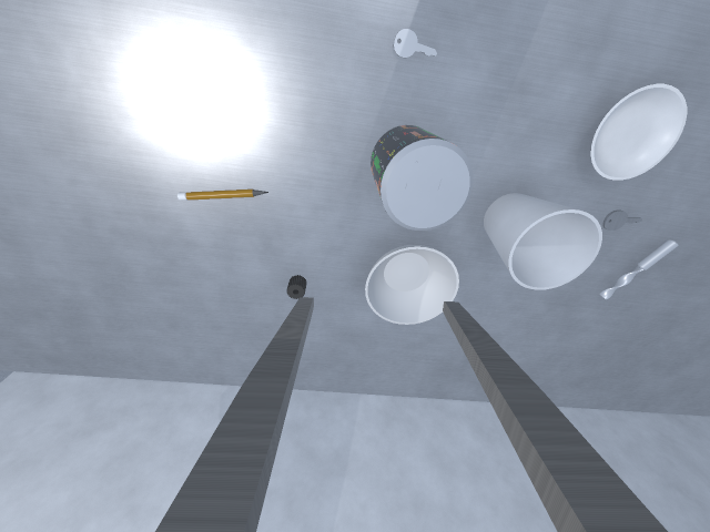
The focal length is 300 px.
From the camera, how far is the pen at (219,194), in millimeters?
Somewhere near 336 millimeters.
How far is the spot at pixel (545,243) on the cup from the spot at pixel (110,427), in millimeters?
My estimate is 743 millimeters.
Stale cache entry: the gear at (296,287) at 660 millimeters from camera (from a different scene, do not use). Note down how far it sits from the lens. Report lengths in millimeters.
That's 385 millimeters.
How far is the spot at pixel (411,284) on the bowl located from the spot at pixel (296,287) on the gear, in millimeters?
Straight line: 153 millimeters.
